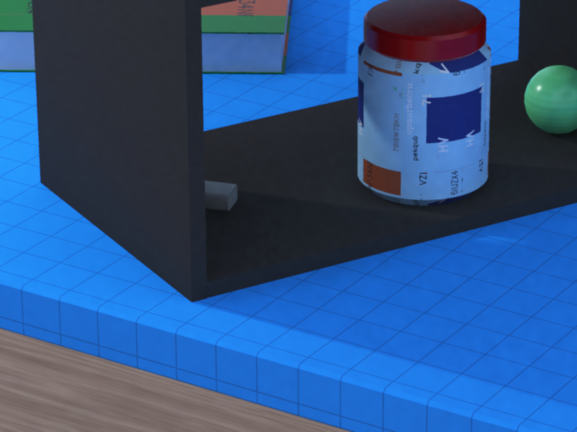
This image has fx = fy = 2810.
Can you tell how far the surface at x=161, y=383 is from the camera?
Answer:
around 3.32 metres
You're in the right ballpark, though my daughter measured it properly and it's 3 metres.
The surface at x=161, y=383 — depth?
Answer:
3 metres
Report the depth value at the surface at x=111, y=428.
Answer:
around 2.91 metres
